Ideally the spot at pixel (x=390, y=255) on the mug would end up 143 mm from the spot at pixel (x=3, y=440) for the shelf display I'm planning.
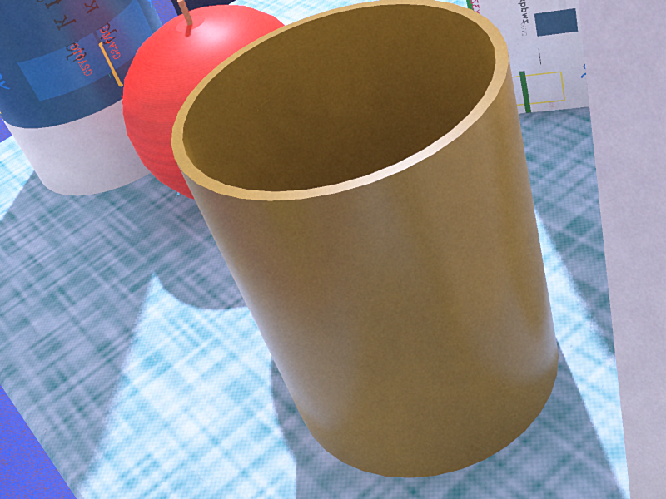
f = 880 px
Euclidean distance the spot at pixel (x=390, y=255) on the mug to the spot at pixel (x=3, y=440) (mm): 1642
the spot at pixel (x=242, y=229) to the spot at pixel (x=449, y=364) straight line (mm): 65
